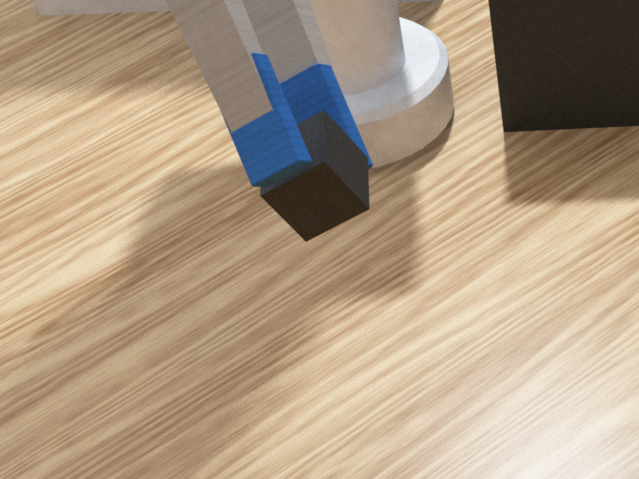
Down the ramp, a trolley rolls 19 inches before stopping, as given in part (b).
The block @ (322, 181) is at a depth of 21.4 inches.
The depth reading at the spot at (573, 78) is 37.2 inches.
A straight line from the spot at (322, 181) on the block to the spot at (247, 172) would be 0.9 inches long.
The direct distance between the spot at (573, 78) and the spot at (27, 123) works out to 11.9 inches.
